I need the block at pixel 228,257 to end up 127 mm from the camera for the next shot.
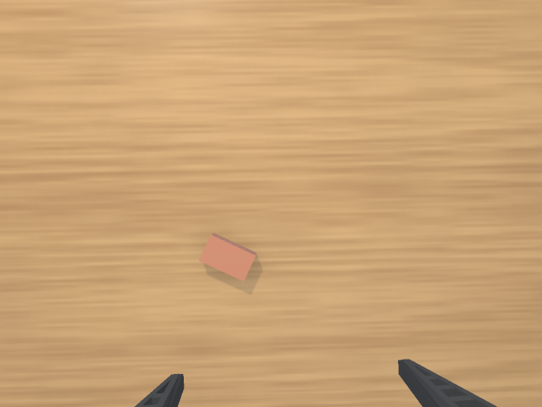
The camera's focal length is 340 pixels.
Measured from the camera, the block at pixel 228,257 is 202 mm away.
